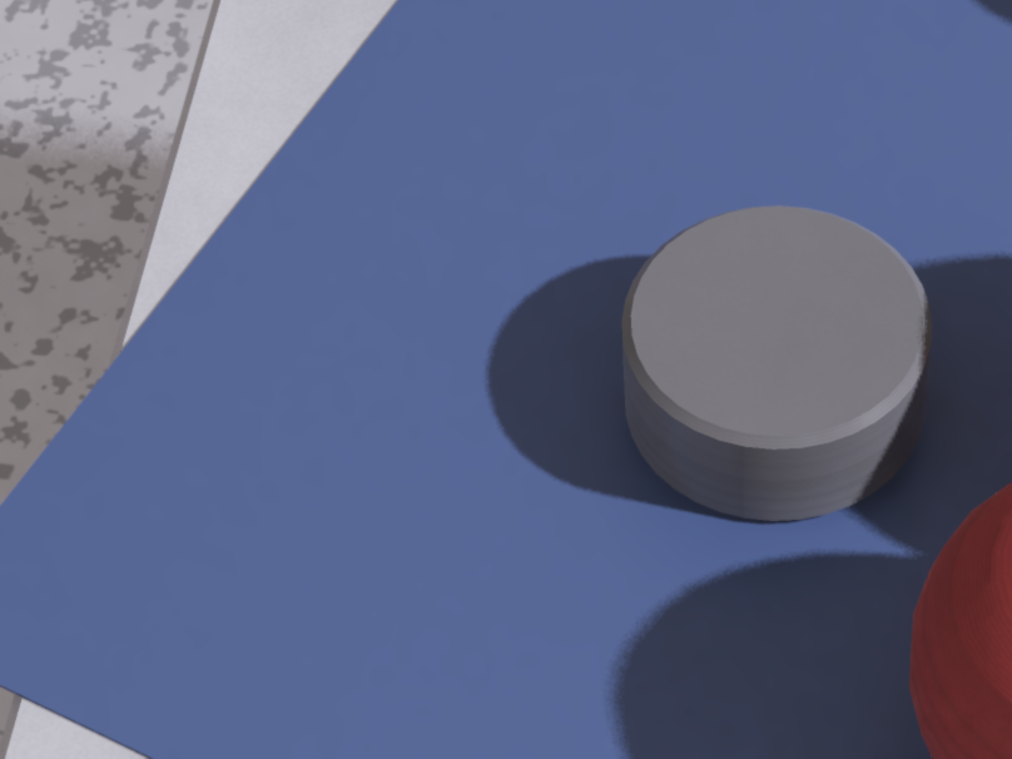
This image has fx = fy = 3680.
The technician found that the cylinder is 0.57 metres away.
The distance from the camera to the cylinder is 0.57 metres.
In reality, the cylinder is 0.047 metres wide.
